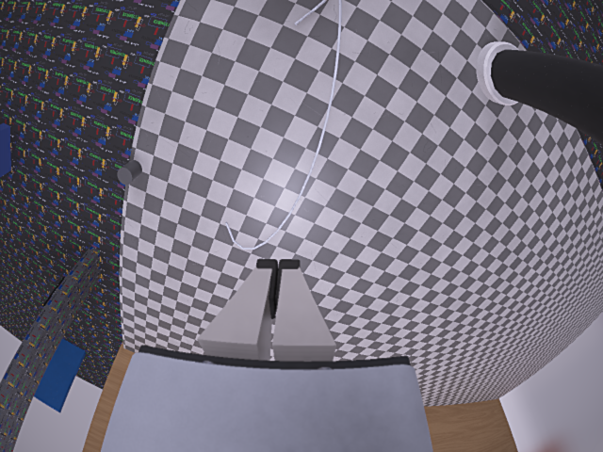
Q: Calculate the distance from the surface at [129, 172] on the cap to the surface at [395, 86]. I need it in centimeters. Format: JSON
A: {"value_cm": 35.5}
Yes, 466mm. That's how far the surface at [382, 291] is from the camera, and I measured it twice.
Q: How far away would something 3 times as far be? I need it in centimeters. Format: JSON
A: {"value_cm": 139.8}
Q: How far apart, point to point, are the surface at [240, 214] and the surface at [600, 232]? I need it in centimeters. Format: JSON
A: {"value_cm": 93.8}
